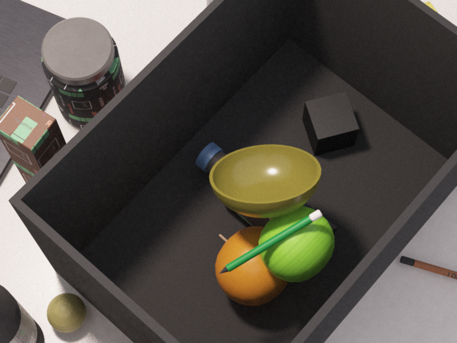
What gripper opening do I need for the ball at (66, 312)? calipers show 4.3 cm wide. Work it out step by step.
Real span ≈ 4.3 cm (given)
There's nothing to calculate: the width is 4.3 cm.
